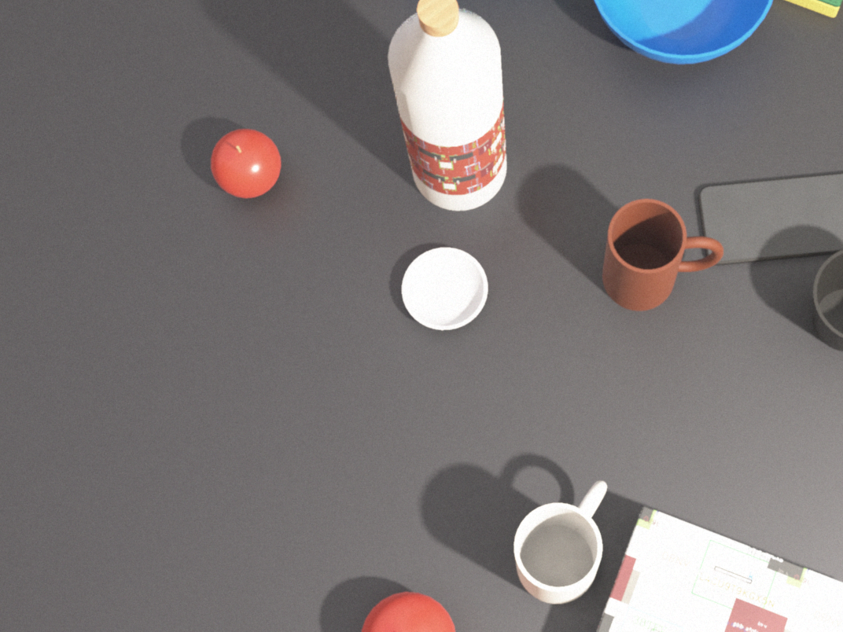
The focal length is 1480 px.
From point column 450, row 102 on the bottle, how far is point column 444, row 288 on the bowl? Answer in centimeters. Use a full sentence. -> The direct distance between point column 450, row 102 on the bottle and point column 444, row 288 on the bowl works out to 24.7 centimeters.
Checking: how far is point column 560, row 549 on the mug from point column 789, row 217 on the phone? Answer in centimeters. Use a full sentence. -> Between point column 560, row 549 on the mug and point column 789, row 217 on the phone, the distance is 36.7 centimeters.
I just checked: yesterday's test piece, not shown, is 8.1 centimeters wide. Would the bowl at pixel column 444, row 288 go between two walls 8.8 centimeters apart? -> yes
